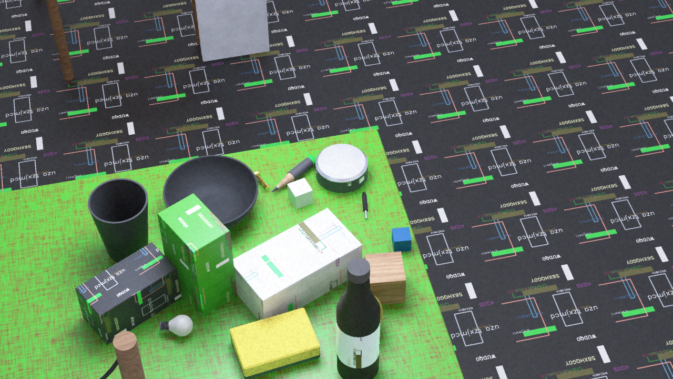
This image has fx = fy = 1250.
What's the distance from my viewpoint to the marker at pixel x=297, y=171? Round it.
The depth is 2 m.
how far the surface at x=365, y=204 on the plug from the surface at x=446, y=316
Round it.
1 m or so.
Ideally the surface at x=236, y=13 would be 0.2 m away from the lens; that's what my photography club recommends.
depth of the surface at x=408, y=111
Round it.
The depth is 3.3 m.
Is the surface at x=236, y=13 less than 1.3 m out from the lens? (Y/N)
N.
